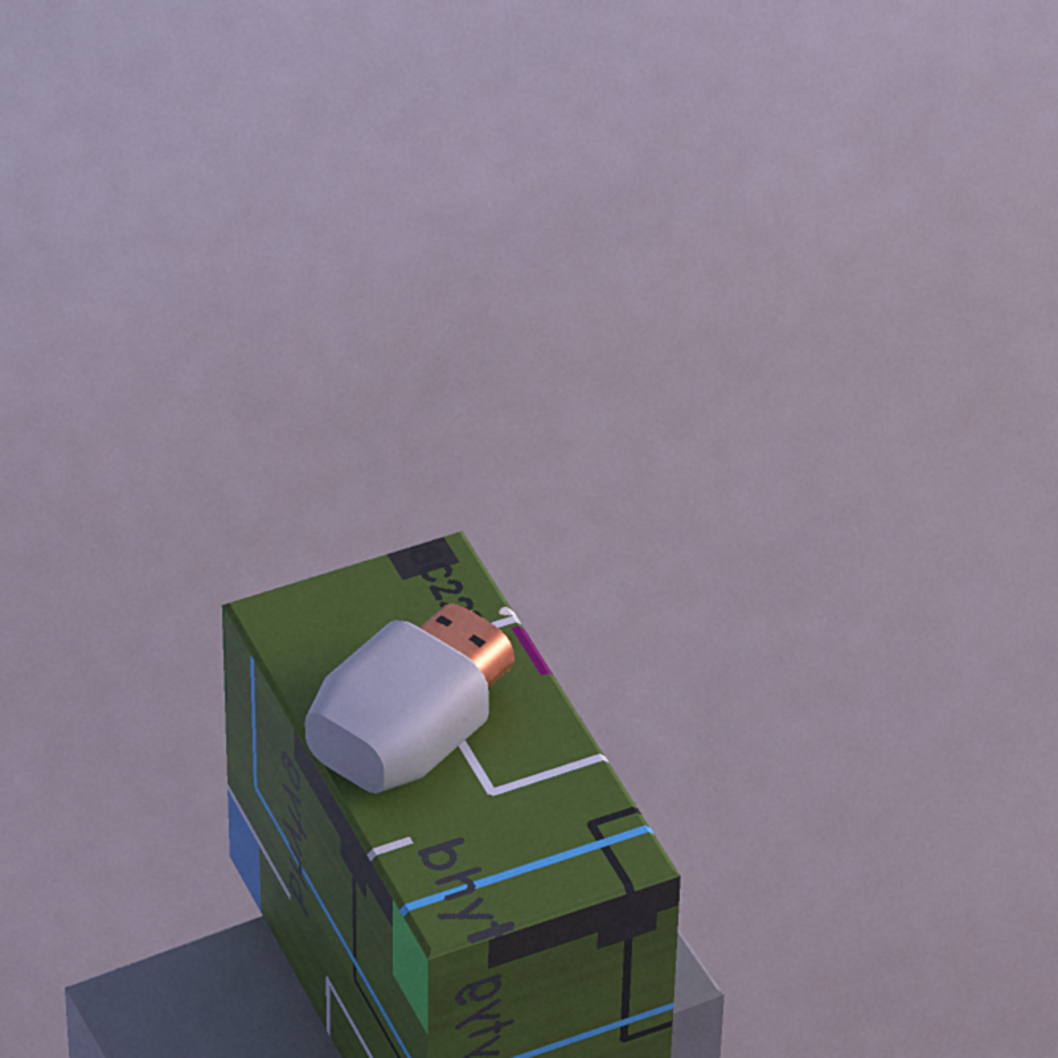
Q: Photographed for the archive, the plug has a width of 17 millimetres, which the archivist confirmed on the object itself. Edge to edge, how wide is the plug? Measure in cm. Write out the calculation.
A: Actual span: about 1.7 cm (as stated)
Answer: 1.7 cm
